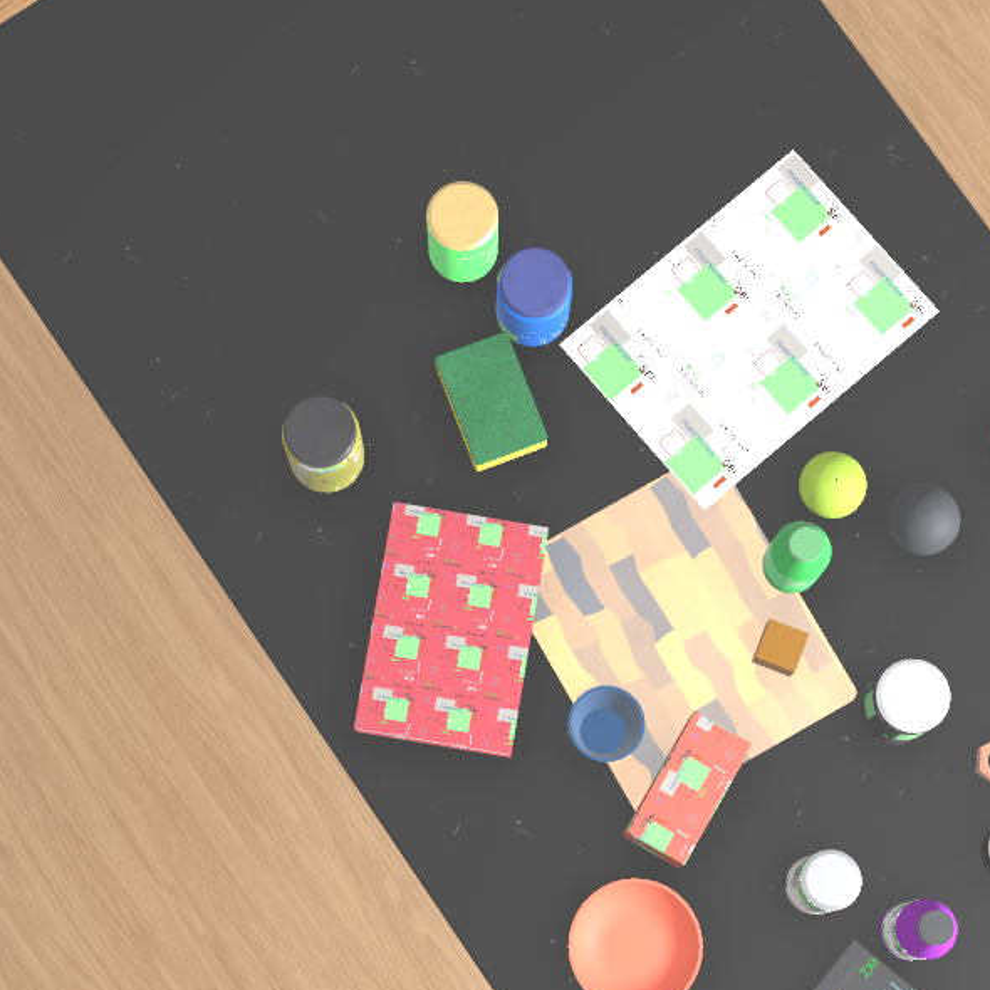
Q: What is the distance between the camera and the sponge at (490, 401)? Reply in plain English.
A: The camera is 2.58 m from the sponge at (490, 401).
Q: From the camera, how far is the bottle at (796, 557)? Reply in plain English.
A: About 2.46 m from the camera.
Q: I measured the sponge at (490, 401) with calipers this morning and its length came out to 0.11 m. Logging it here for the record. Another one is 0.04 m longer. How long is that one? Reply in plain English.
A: That would be 0.15 m.
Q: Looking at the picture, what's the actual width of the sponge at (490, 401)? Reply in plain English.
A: 0.07 m wide.
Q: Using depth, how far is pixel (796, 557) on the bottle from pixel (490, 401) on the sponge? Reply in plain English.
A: 0.31 m
